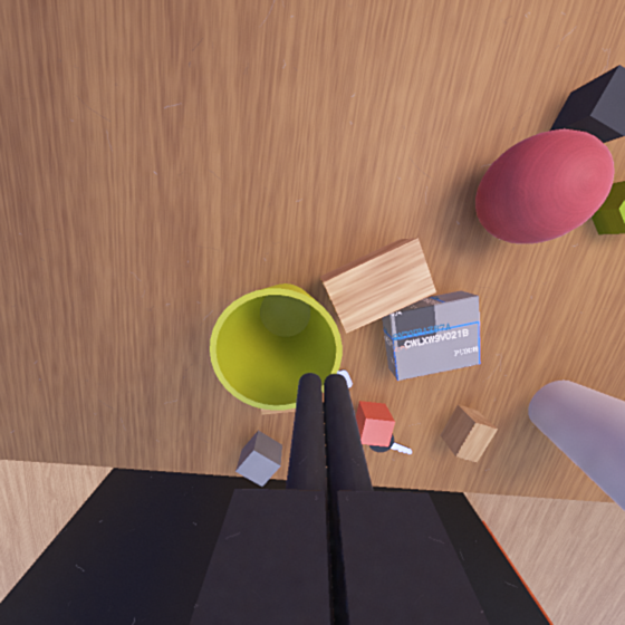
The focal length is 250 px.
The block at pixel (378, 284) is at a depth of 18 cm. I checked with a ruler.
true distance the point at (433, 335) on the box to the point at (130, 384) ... 26 cm
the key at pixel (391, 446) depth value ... 25 cm
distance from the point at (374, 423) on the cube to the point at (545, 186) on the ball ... 20 cm
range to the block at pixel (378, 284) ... 18 cm
